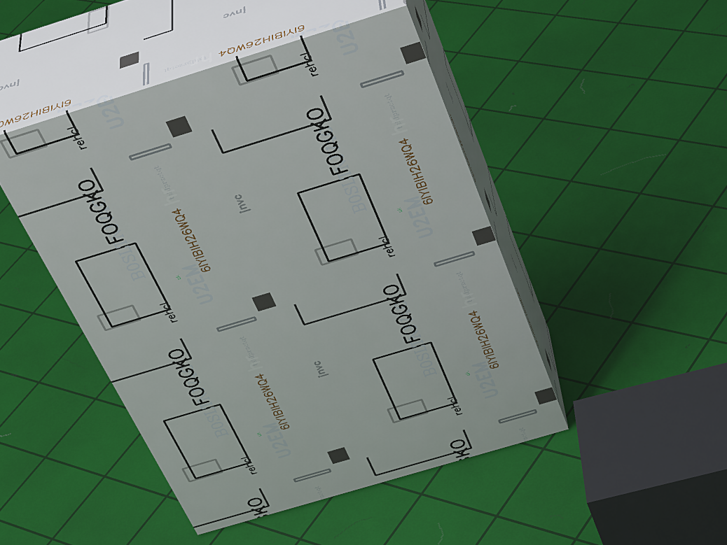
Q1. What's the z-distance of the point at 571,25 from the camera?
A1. Approx. 41.4 in

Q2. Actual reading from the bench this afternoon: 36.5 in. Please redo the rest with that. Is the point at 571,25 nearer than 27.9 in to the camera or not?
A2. No

